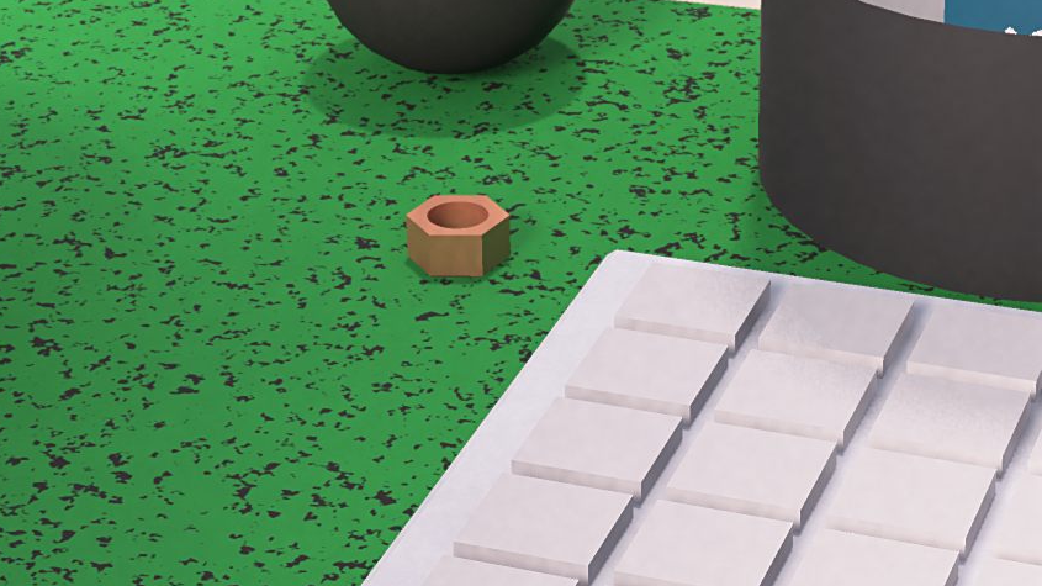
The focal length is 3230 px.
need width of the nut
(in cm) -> 1.5 centimetres
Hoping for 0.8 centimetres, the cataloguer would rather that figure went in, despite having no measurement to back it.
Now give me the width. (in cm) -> 1.5 centimetres
